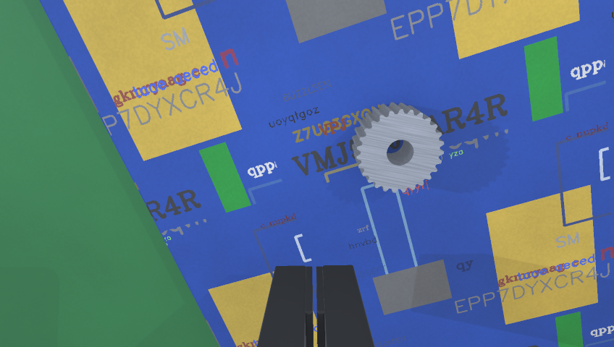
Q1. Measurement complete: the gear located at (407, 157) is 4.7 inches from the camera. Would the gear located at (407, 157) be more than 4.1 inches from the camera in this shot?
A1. Yes.

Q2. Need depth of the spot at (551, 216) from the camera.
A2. About 5.4 inches.

